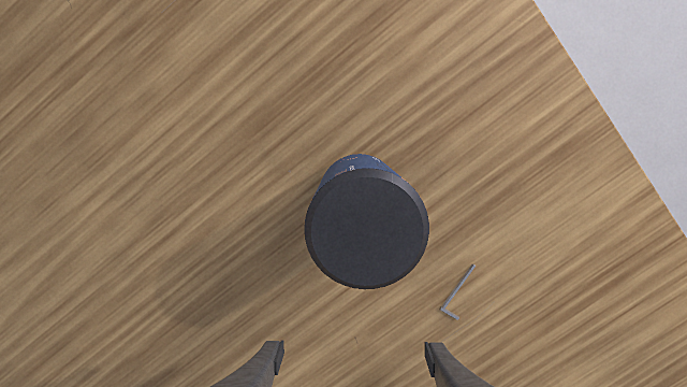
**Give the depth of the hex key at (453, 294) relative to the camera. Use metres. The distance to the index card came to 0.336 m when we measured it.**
0.315

